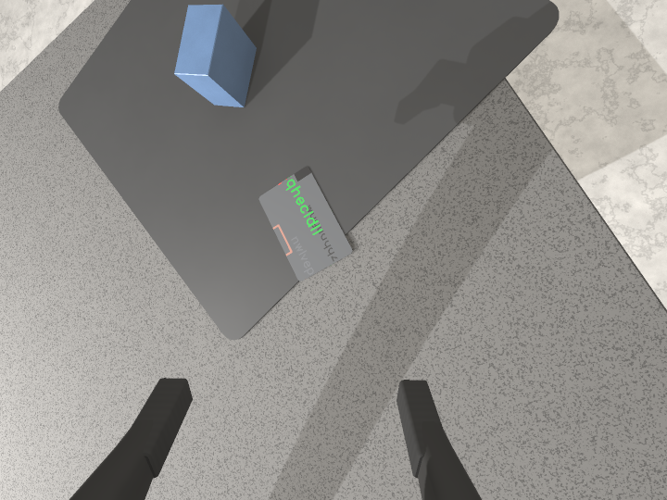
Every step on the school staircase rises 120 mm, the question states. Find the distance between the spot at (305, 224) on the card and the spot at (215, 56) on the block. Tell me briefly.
Roughly 149 mm.
